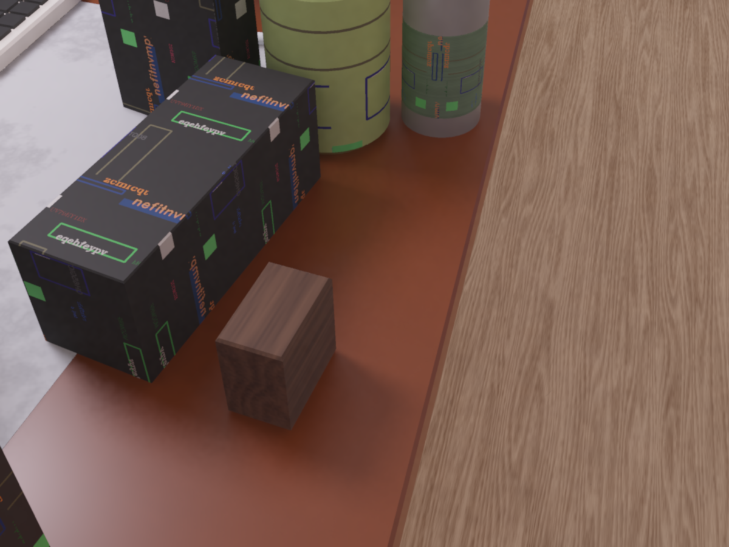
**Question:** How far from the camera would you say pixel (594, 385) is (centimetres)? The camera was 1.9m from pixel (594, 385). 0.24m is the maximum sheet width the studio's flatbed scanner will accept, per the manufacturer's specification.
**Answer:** 190 cm

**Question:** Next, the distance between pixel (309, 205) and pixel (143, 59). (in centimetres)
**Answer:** approx. 19.3 cm

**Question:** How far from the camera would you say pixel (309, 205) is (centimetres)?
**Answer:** approx. 71.8 cm

